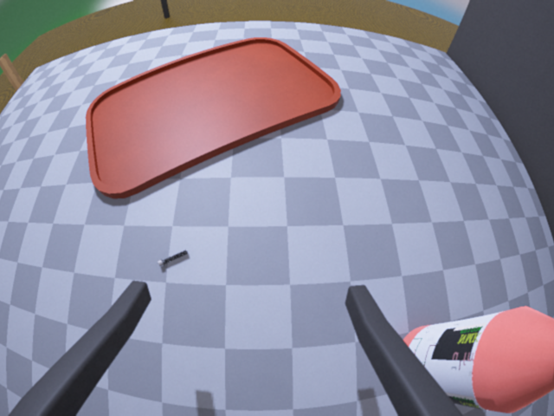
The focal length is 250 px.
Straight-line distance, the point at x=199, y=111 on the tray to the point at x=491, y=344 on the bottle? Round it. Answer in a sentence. Measured point to point, the point at x=199, y=111 on the tray and the point at x=491, y=344 on the bottle are 31 cm apart.
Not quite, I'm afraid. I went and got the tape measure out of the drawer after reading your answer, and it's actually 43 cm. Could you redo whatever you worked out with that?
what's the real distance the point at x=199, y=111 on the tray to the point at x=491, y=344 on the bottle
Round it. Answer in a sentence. In the real scene, the point at x=199, y=111 on the tray and the point at x=491, y=344 on the bottle are separated by 43 cm, point to point.
